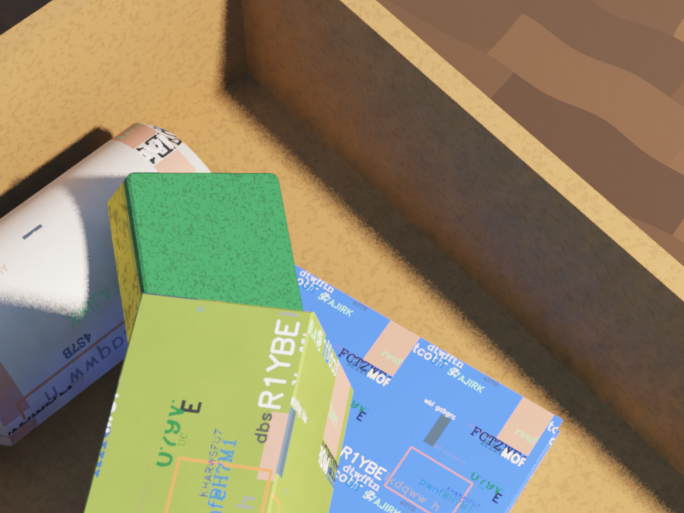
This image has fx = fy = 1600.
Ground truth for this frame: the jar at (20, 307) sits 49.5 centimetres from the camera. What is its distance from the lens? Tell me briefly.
Measured from the camera, the jar at (20, 307) is 49.5 centimetres away.
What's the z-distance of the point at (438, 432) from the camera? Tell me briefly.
Measured from the camera, the point at (438, 432) is 52.6 centimetres away.
